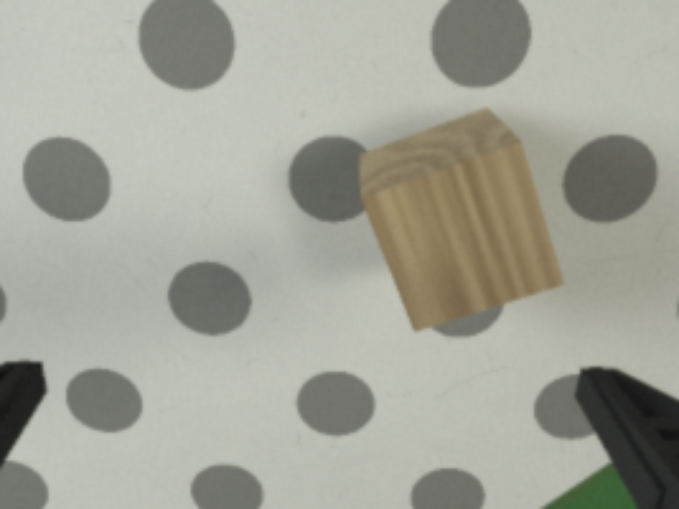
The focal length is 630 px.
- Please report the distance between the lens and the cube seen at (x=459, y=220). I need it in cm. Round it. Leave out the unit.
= 12
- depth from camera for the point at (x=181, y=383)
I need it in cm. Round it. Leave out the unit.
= 18
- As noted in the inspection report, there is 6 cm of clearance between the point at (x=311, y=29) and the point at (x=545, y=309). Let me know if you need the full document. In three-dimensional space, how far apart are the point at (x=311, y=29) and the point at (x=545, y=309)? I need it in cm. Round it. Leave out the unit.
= 6
